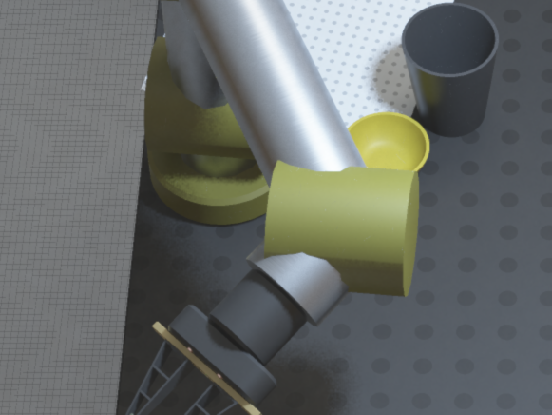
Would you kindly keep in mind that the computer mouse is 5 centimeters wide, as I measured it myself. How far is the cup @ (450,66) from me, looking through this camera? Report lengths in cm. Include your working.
True size ≈ 7.6 cm
Edge pixels: (405, 61), (491, 77)
Size in pixels = √((491 − 405)² + (77 − 61)²) = 87 px
Focal length ≈ 3480 px
Distance from the camera = focal length × true size ÷ size in pixels = 3480 × 7.6 ÷ 87 = 304.0 cm
